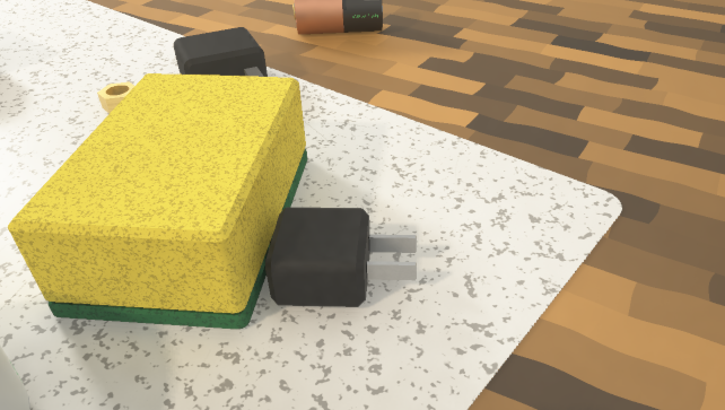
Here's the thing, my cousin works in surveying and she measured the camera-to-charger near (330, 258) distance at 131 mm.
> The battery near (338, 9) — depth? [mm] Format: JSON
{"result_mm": 259}
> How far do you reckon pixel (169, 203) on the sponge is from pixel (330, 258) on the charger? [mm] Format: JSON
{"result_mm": 35}
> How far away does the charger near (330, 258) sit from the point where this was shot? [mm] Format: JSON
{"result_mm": 131}
